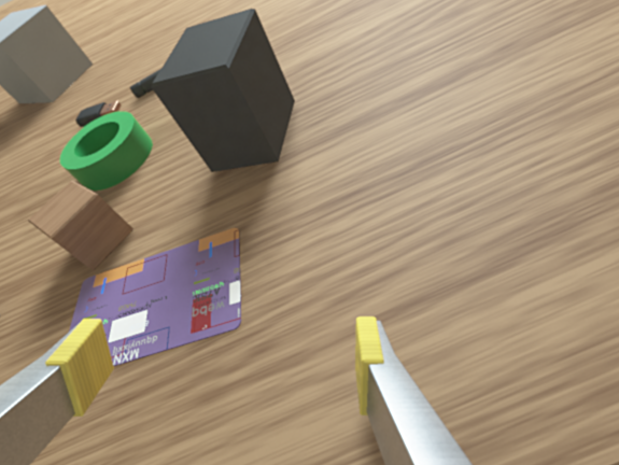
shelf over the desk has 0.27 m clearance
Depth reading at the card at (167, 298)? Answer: Its depth is about 0.189 m.
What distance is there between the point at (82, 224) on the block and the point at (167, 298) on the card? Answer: About 0.06 m.
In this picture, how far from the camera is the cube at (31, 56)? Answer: Maybe 0.365 m.
